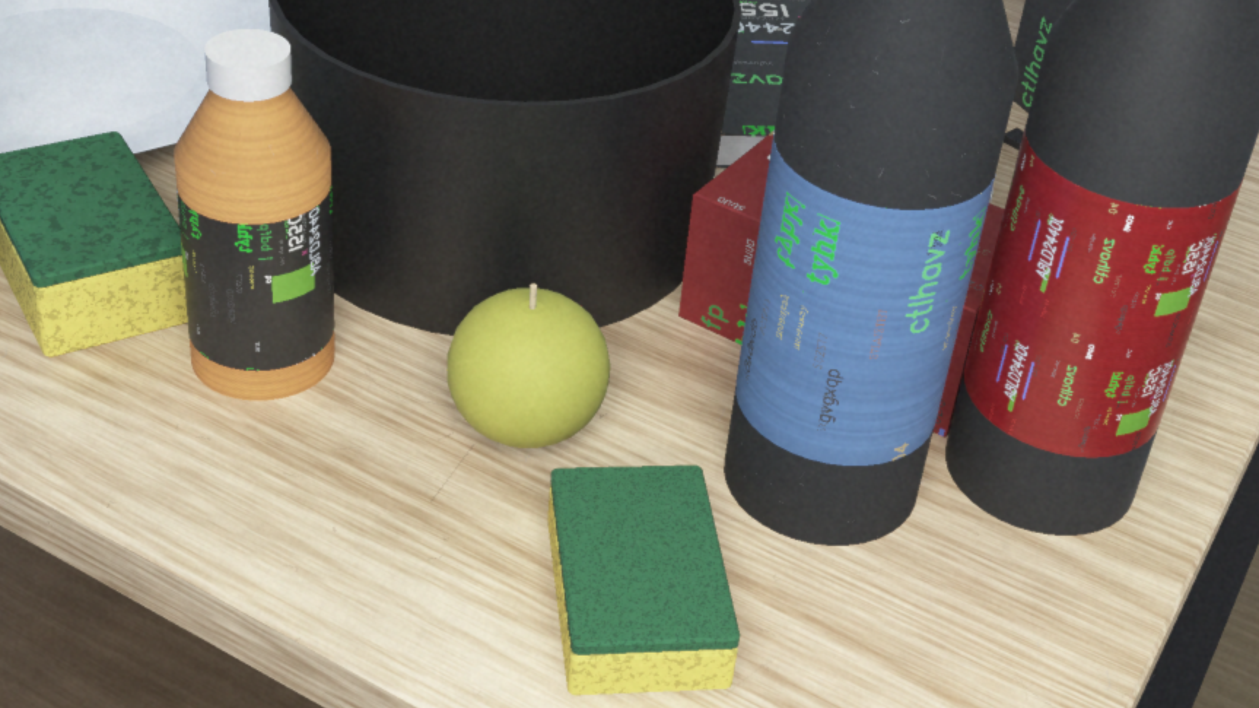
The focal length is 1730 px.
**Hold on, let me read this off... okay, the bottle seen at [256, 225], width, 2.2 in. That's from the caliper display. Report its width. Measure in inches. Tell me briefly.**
2.2 in

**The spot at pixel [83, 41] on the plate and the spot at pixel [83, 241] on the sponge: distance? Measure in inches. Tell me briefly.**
It comes to 9.5 in.

